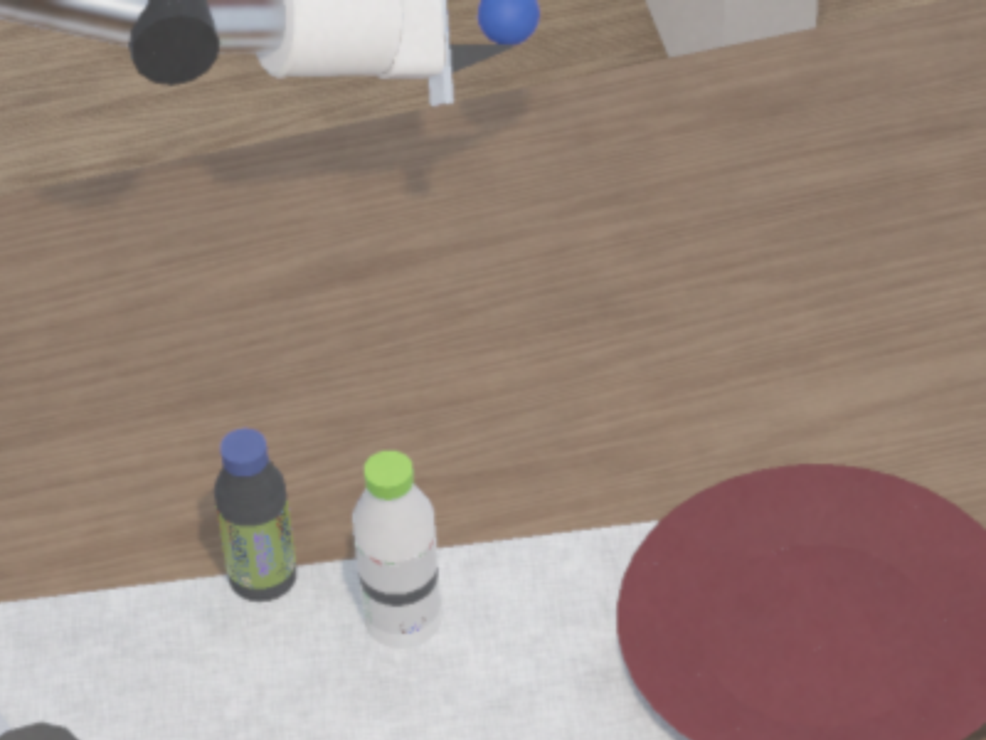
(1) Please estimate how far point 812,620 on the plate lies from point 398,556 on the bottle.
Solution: 28 cm
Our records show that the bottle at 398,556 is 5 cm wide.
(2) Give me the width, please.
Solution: 5 cm
